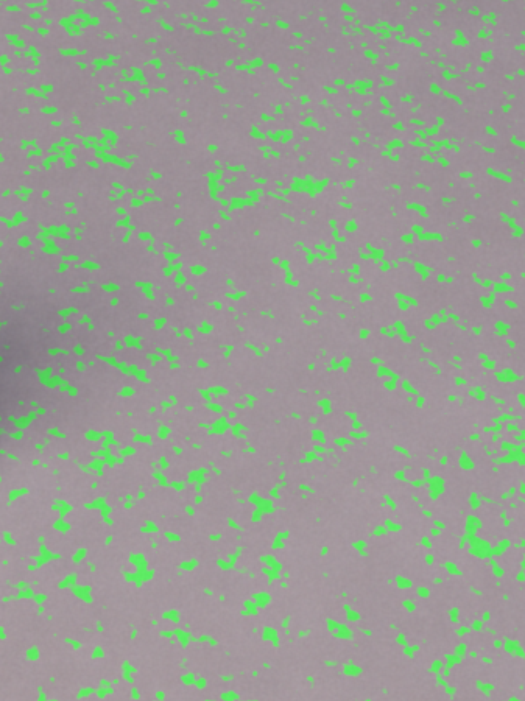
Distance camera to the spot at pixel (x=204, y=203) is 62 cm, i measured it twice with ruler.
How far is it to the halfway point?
31 cm

